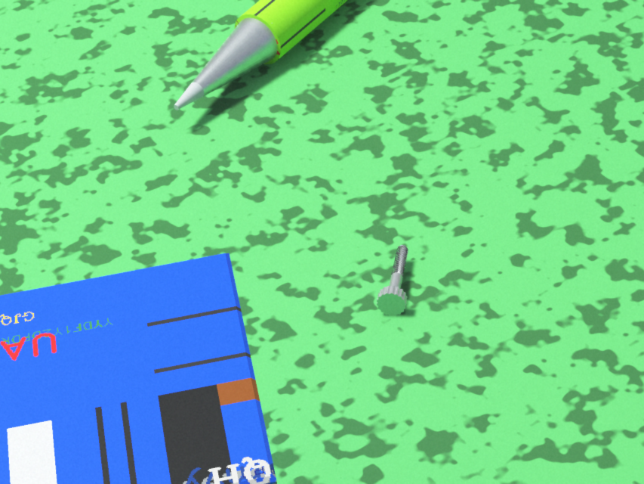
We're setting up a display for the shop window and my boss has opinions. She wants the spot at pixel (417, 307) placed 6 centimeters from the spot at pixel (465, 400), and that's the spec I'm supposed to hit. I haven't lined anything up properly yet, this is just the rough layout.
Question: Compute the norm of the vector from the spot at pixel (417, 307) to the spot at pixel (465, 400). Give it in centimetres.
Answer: 3.6 cm

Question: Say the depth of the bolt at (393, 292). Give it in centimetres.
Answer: 50.2 cm

